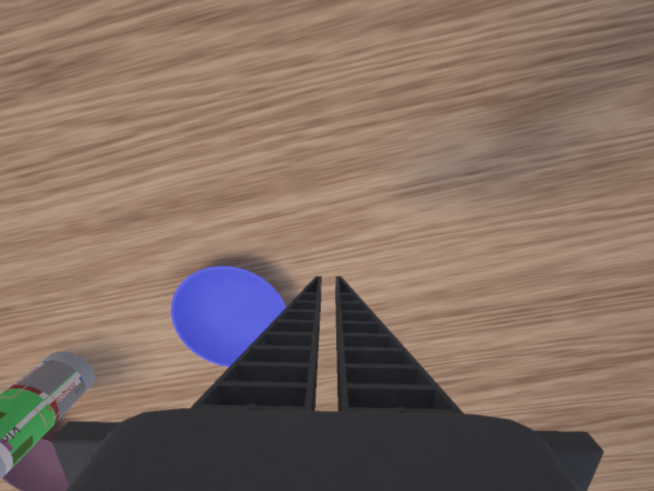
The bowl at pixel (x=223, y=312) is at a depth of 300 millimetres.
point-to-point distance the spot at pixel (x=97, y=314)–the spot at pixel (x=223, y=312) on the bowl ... 132 millimetres.
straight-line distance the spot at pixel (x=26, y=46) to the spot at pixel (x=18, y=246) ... 173 millimetres.
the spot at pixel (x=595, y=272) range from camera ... 277 millimetres.
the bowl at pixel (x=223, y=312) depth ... 300 millimetres.
